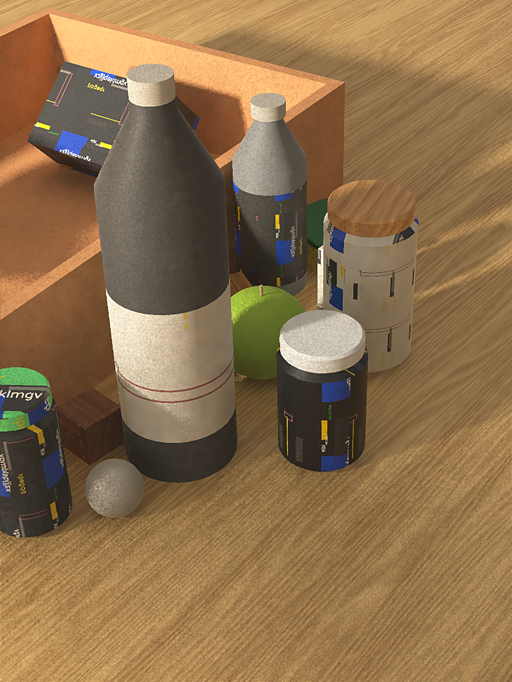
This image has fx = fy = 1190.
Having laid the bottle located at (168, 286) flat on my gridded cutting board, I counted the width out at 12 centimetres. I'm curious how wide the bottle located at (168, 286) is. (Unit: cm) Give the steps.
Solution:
True size = 12.0 cm (given)
So the width is 12.0 cm.
